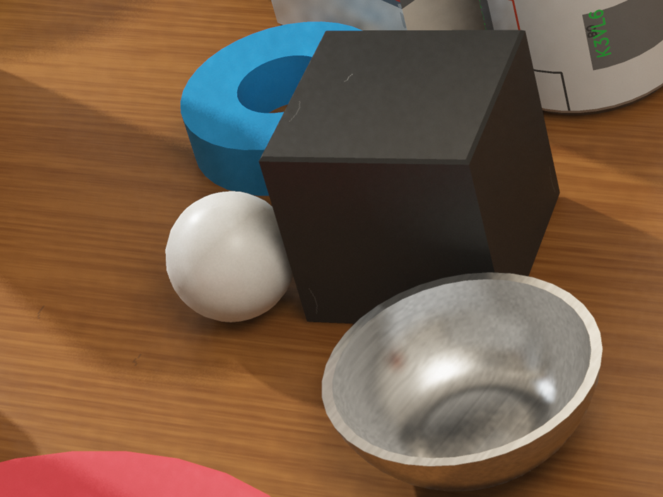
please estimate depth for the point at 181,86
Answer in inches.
~36 in
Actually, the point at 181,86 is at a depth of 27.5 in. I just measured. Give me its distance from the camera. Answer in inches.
27.5 in
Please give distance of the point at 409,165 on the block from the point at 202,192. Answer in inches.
~4.1 in
